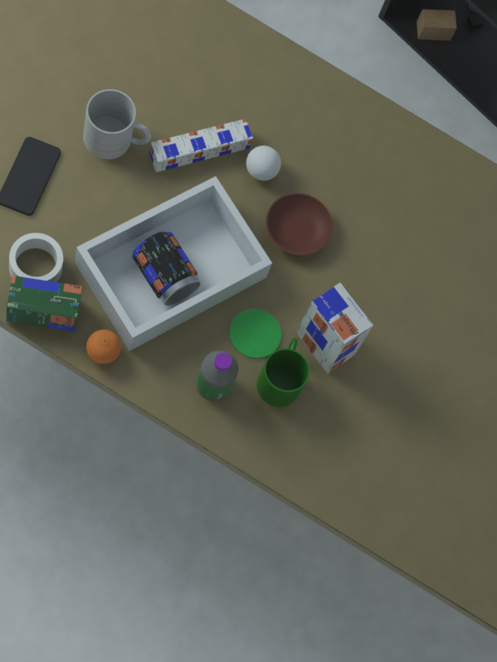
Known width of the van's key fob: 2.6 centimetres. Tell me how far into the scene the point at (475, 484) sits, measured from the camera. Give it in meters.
approx. 3.09 m
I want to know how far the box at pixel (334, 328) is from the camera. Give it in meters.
approx. 2.98 m
